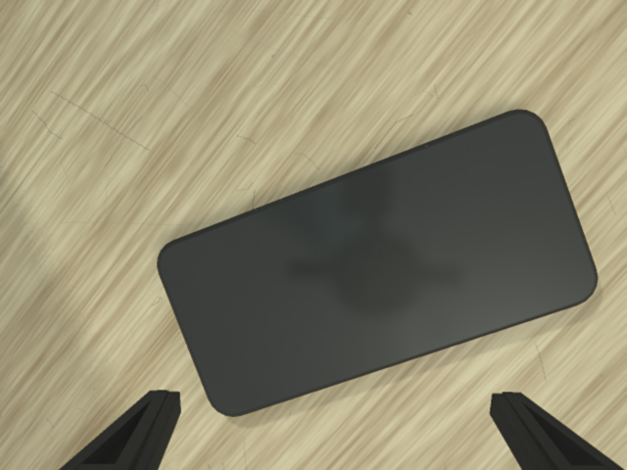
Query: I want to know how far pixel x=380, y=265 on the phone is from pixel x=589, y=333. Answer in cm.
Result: approx 8.2cm
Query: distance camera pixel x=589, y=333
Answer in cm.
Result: Pixel x=589, y=333 sits about 18.4cm away.
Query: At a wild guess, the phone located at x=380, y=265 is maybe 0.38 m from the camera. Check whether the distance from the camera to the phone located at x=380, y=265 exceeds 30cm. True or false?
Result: false
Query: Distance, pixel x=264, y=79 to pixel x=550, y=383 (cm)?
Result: Around 15.7cm, point to point.
